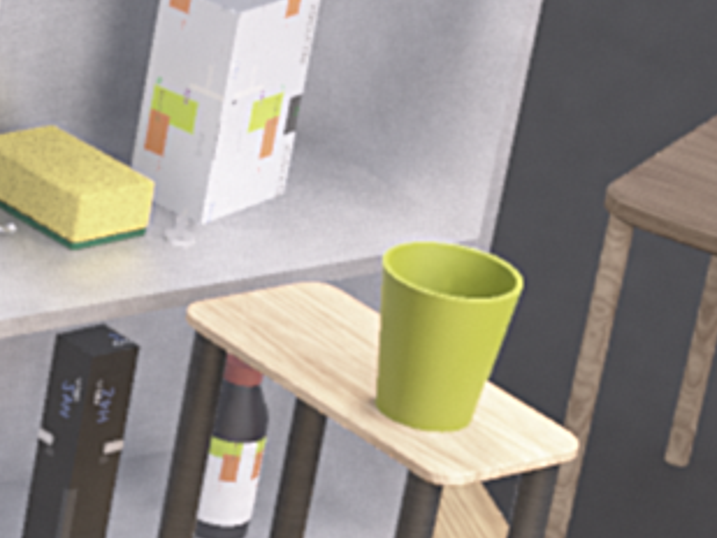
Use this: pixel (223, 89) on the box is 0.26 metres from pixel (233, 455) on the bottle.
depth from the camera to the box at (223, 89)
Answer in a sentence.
Relative to the camera, the box at (223, 89) sits at a depth of 2.8 metres.
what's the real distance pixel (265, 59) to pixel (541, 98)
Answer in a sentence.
Measured in 3D, the distance from pixel (265, 59) to pixel (541, 98) is 3.02 metres.
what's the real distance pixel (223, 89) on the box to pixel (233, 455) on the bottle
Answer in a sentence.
Taking depth into account, pixel (223, 89) on the box and pixel (233, 455) on the bottle are 0.26 metres apart.
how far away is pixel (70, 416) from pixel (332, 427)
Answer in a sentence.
Pixel (332, 427) and pixel (70, 416) are 0.29 metres apart.
